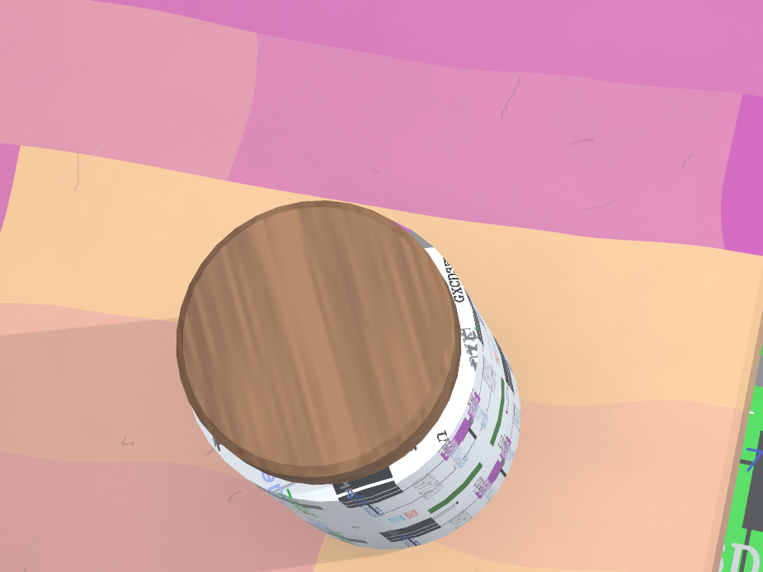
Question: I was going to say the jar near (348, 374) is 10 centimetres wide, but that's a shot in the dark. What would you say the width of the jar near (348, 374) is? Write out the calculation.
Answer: Distance: about 59.7 cm
Edge pixels: (220, 455), (472, 301)
Span in the image = sqrt((472 - 220)^2 + (455 - 301)^2) = 295 px
Focal length: about 2720 px
Actual span = distance * span in the image / focal length = 59.7 * 295 / 2720 = 6.5 cm
